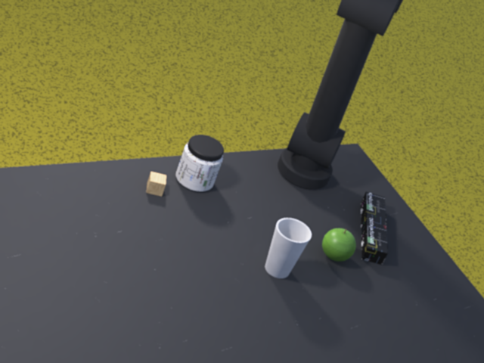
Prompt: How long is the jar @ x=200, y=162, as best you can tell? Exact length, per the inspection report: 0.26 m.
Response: 0.26 m

